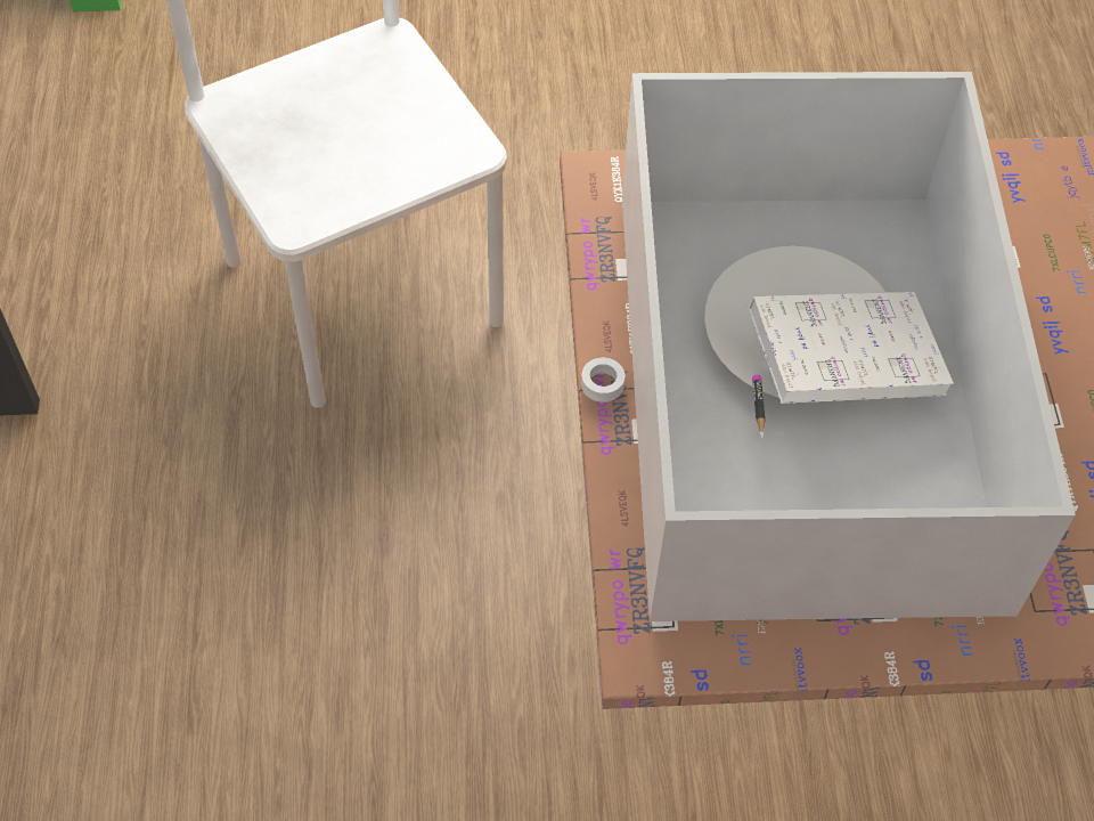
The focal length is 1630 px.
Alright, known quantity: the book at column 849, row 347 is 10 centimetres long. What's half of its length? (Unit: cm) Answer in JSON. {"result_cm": 5}
